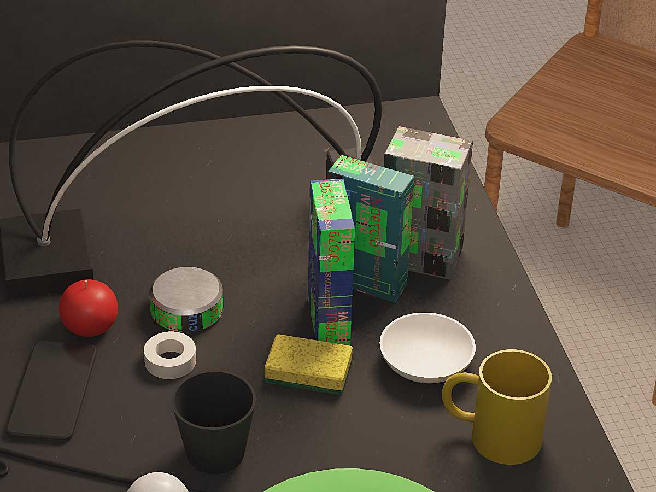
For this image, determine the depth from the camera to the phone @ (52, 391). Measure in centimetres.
171 cm
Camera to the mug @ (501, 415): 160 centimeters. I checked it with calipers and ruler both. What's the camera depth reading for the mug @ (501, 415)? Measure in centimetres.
160 cm
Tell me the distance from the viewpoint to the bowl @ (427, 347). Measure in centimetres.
177 cm
